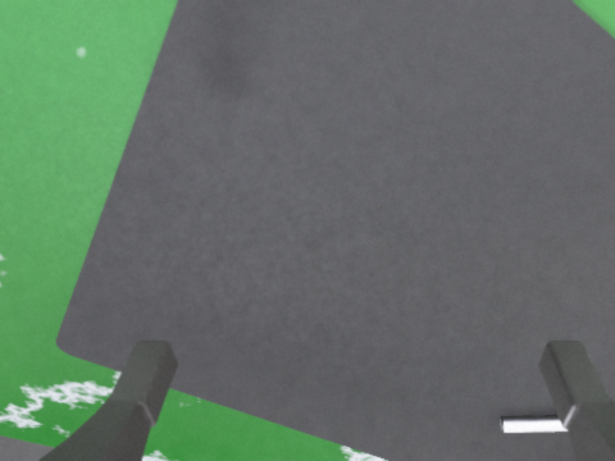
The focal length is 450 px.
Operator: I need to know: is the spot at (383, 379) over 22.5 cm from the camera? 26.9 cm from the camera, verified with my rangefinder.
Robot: Yes.
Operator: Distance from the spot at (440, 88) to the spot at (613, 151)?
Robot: 7.1 cm.
